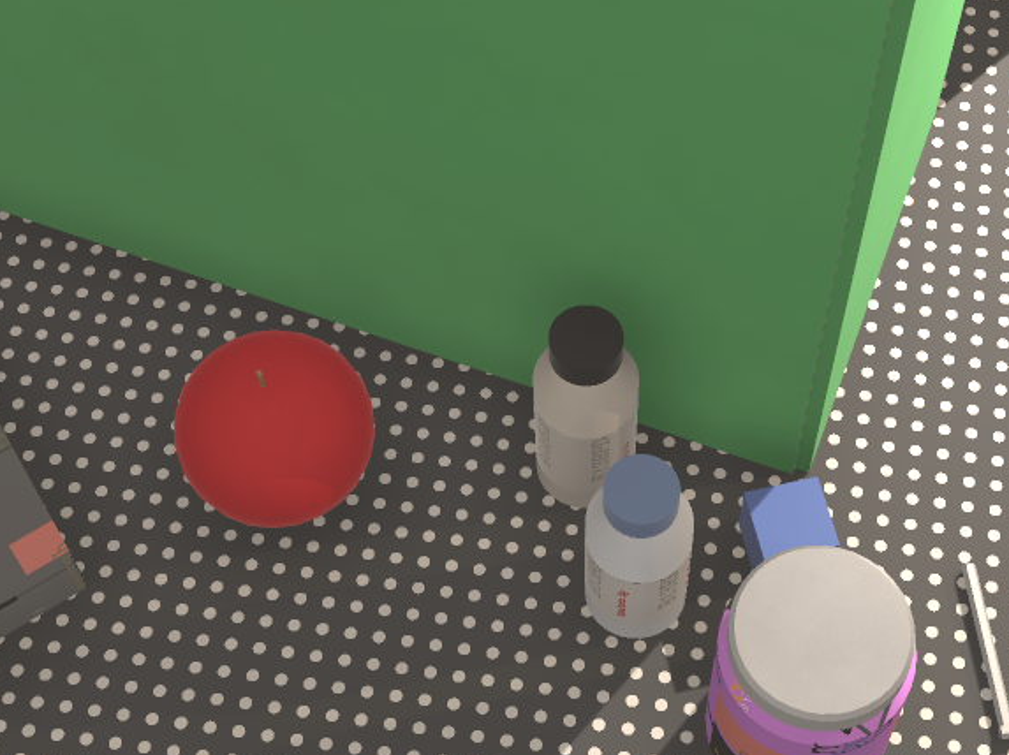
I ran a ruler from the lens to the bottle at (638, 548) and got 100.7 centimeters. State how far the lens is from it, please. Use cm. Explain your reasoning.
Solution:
Depth = 100.7 cm (your figure)
There's nothing to calculate: the depth is 100.7 cm.
